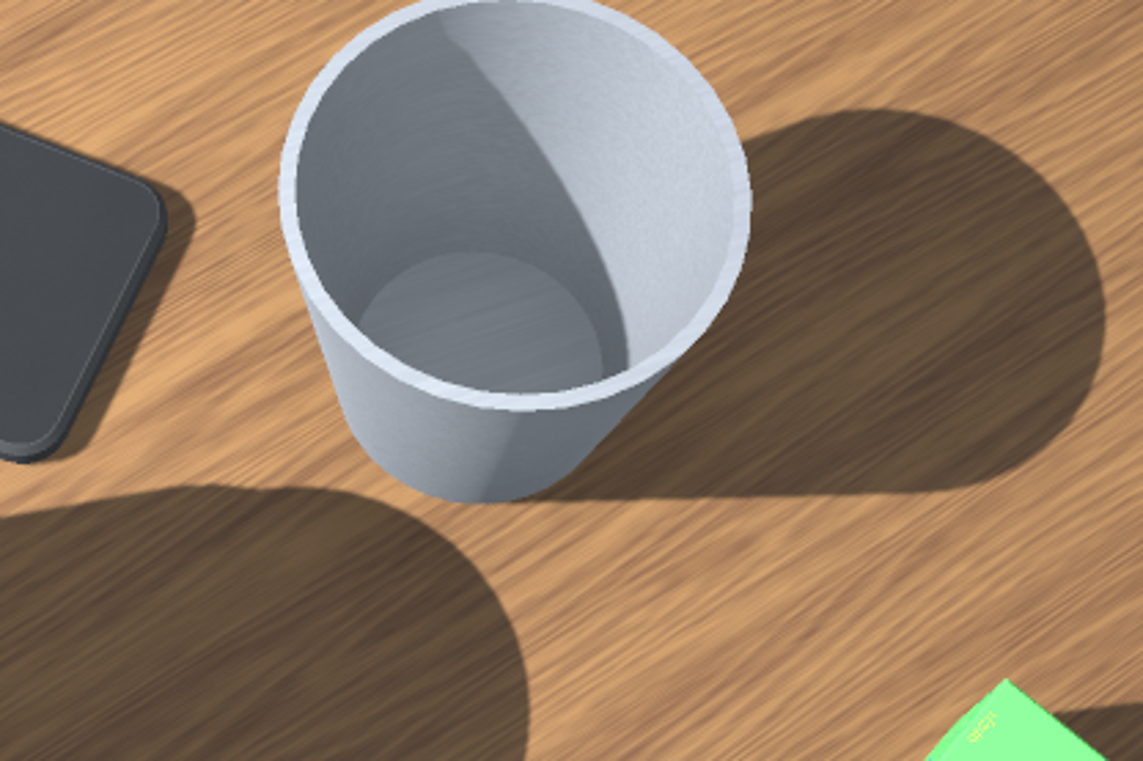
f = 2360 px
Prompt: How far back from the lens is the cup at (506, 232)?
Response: 501 mm.

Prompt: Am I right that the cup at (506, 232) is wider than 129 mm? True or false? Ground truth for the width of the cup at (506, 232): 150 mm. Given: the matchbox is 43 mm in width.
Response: True.

